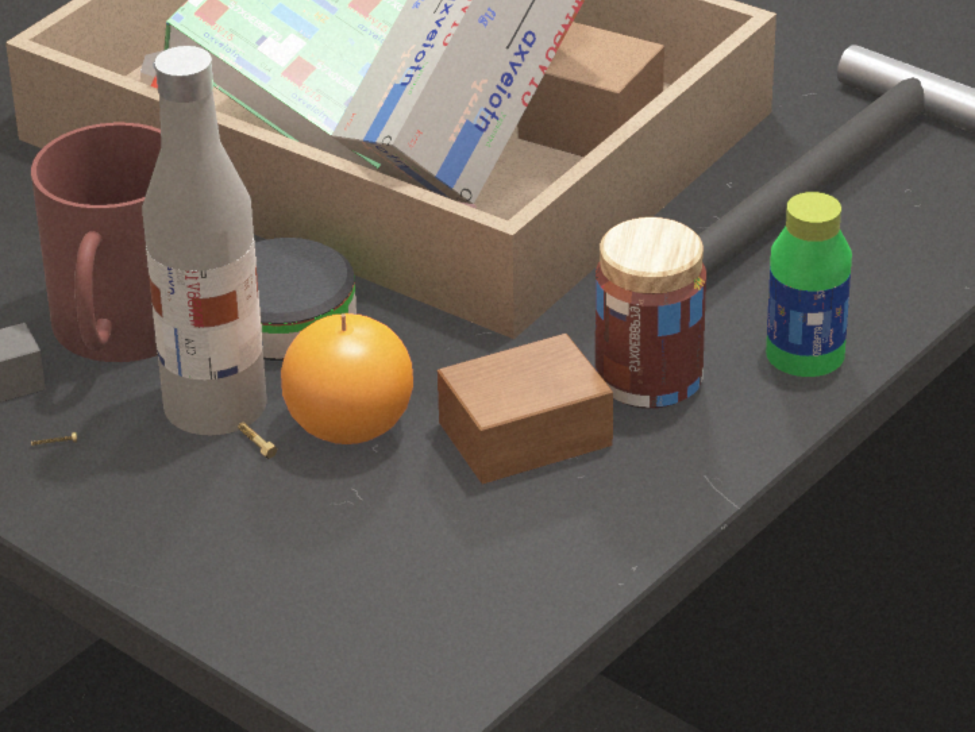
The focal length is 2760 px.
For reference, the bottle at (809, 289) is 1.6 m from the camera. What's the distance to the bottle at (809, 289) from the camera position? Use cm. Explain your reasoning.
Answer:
Distance = 160.0 cm (your figure)
No estimate is needed, so the answer is 160.0 cm.
